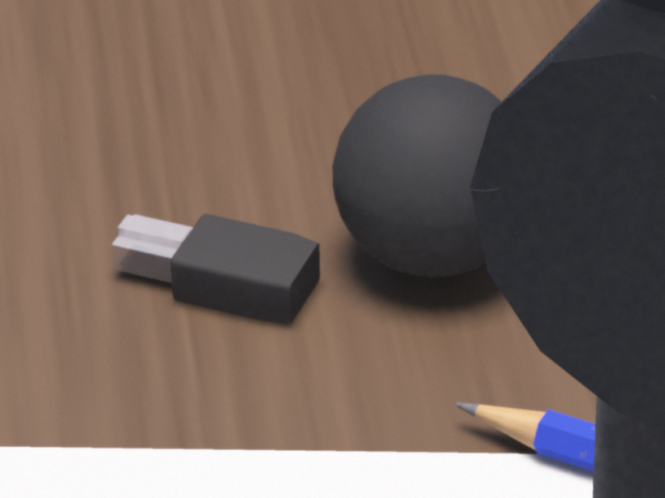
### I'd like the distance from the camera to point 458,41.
30.3 inches.

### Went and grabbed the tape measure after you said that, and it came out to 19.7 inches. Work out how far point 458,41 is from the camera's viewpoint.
19.7 inches.

